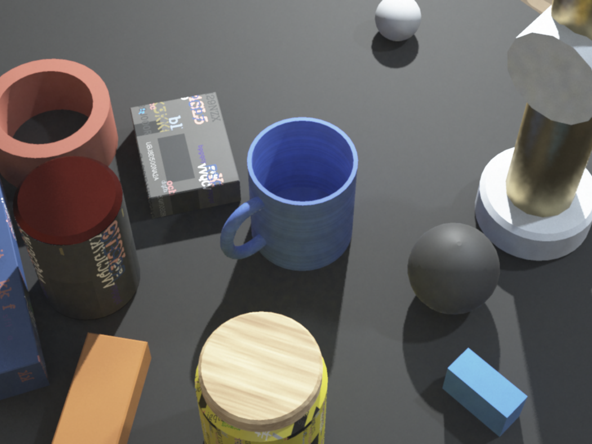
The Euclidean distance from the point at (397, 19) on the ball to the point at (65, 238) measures 14.7 inches.
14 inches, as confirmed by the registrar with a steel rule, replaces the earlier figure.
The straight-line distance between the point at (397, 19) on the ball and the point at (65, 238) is 14 inches.
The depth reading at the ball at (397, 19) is 34.7 inches.
